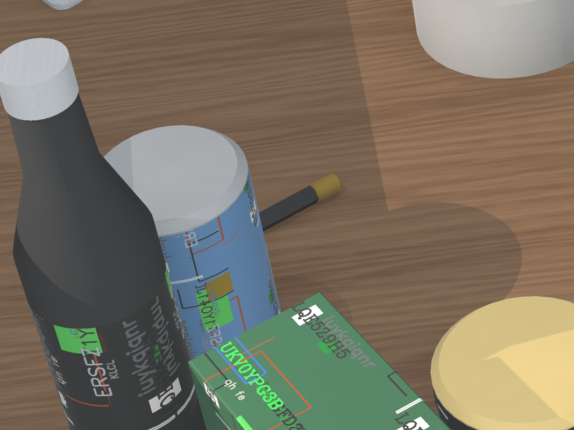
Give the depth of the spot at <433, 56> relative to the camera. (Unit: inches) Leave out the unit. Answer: 45.9
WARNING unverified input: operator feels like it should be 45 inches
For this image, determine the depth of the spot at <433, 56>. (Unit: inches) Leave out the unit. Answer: 45.9
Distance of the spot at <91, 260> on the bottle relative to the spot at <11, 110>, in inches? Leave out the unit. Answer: 2.9
